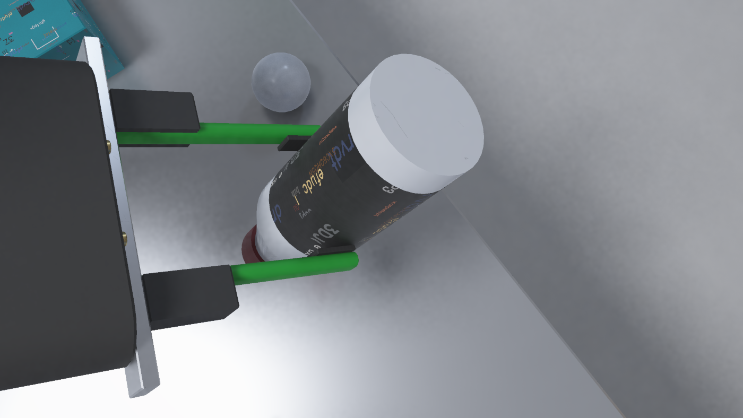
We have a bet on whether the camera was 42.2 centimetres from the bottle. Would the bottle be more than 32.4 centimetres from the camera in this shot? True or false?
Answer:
False.
